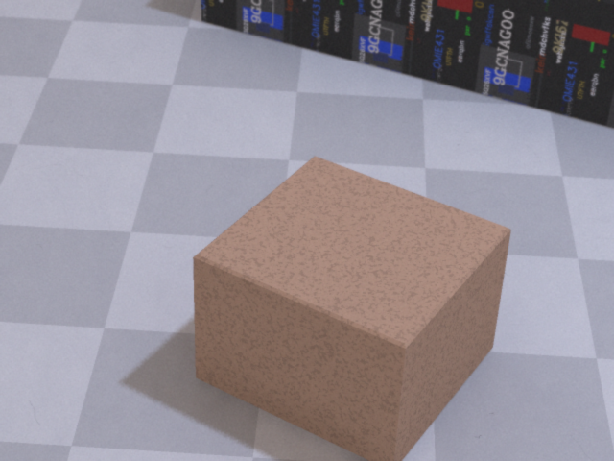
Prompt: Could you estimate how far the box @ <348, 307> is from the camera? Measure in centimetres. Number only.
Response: 33.8

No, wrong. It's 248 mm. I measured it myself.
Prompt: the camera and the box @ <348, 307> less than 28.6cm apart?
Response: Yep

